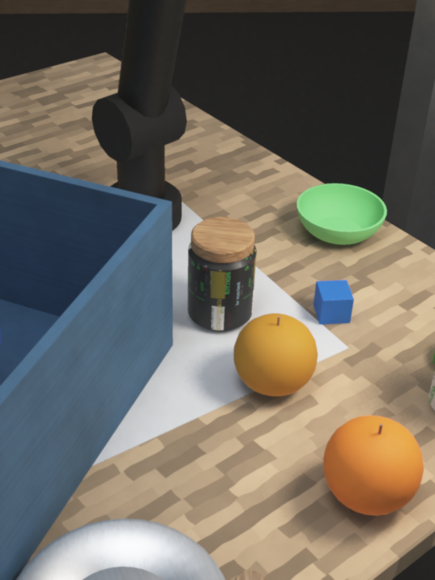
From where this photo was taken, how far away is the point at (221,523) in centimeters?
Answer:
68.3
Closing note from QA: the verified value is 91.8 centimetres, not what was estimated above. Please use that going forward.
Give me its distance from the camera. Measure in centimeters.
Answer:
91.8
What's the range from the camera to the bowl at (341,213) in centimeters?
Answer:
139.9
